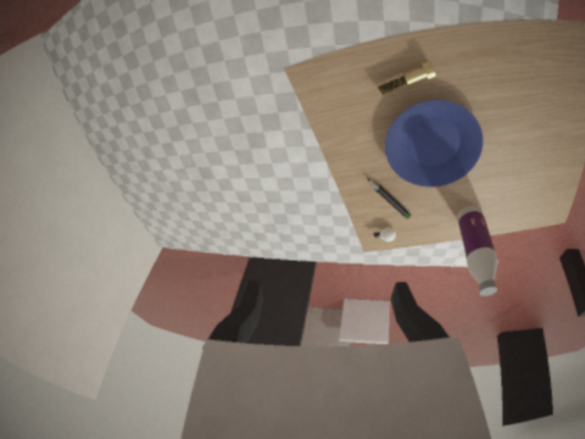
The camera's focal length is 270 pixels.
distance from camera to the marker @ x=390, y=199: 0.458 metres
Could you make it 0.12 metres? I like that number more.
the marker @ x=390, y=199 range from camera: 0.458 metres
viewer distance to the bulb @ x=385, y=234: 0.513 metres
